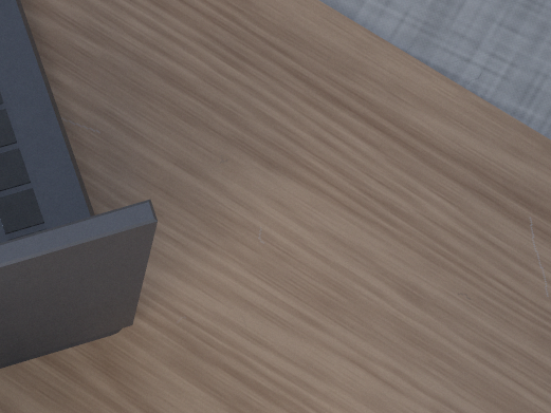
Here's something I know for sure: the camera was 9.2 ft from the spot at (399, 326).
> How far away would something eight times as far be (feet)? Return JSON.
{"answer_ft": 73.6}
